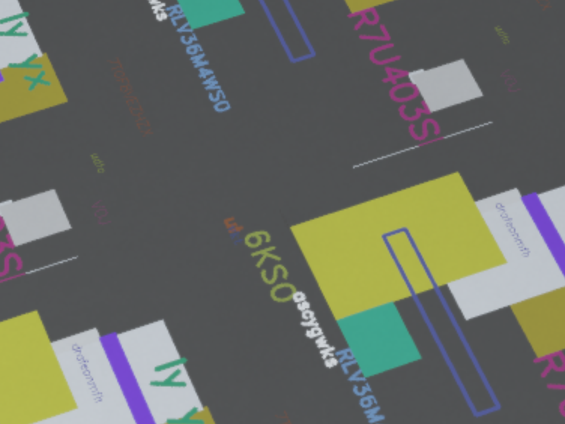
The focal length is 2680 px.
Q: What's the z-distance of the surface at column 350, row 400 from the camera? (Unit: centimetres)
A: 48.7
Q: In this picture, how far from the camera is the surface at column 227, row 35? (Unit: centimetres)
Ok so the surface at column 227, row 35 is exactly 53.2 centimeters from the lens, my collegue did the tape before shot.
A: 53.2
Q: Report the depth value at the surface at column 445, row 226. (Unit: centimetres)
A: 50.9
